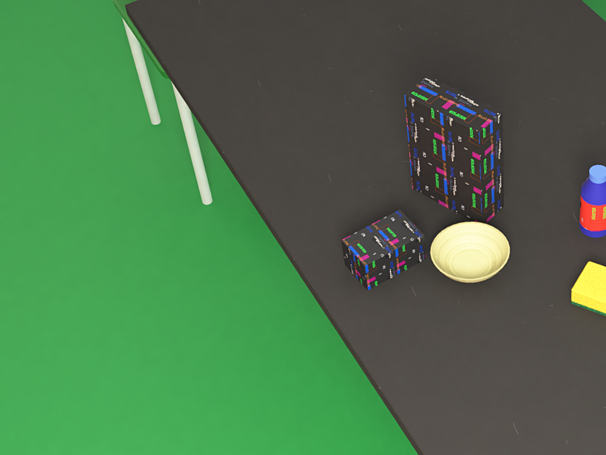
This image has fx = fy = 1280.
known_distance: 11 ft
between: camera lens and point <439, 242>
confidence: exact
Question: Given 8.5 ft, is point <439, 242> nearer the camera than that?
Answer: No.

